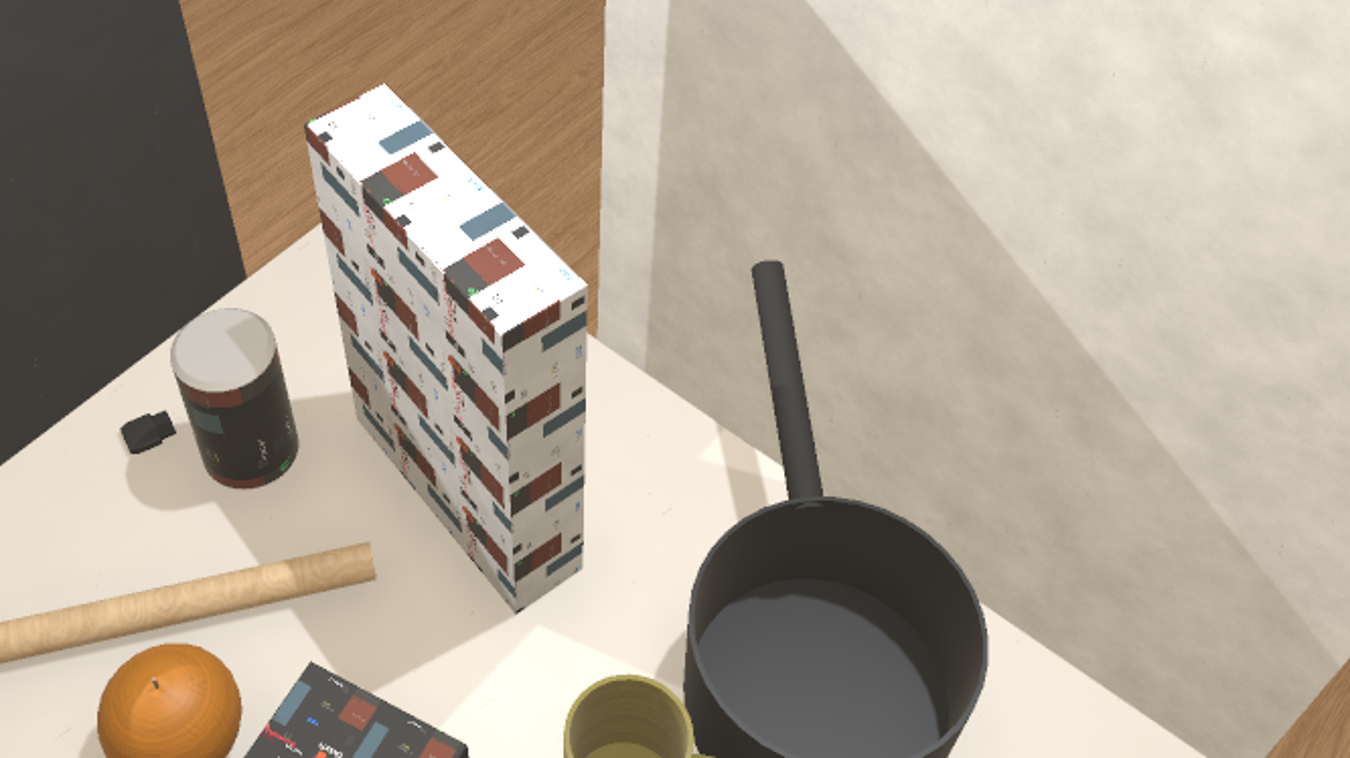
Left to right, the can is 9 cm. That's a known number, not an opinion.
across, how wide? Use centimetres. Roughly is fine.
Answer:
9 cm
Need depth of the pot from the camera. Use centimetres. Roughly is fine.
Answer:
134 cm
